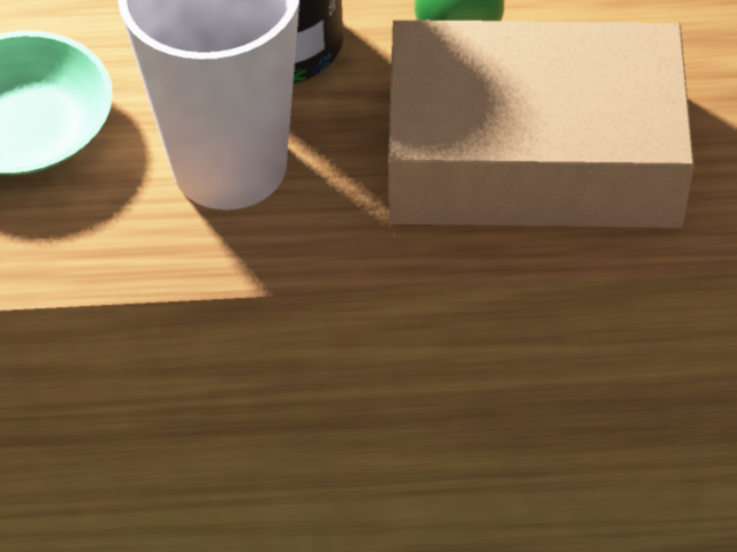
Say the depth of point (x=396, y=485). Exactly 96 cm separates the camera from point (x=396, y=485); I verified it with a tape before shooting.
96 cm
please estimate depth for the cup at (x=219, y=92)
77.9 cm
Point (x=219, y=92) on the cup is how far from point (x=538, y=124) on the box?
14.1 cm
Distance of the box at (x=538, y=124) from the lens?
82.3 cm
